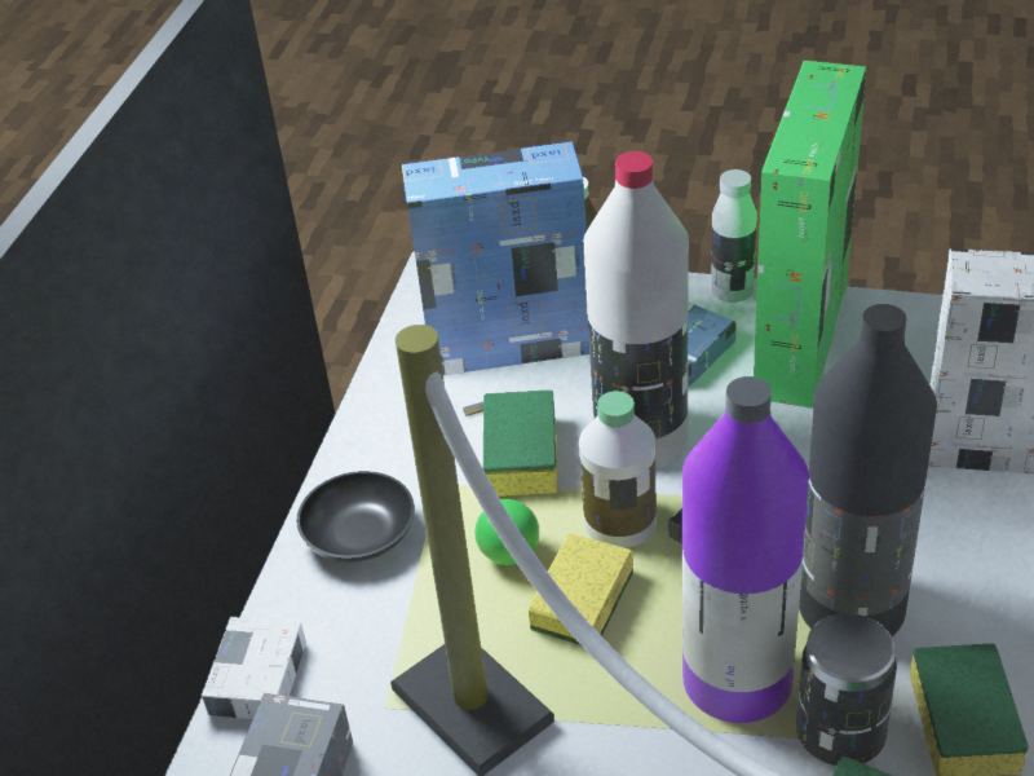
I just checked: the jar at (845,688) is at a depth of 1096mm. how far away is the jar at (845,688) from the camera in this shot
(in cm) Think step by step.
Depth ≈ 109.6 cm (from the question)
Answer: 109.6 cm
